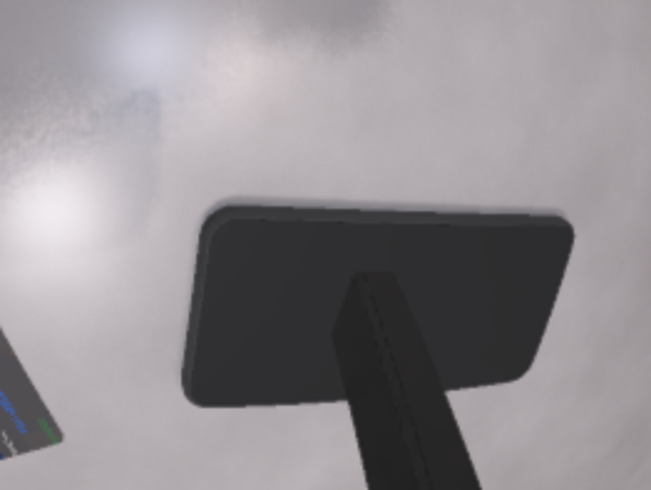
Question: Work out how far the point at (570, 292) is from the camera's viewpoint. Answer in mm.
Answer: 259 mm.

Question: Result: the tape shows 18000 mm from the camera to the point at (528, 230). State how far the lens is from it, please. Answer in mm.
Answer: That 18000 mm doesn't fit this picture. I'd estimate 223 mm.

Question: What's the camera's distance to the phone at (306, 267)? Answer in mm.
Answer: 193 mm.

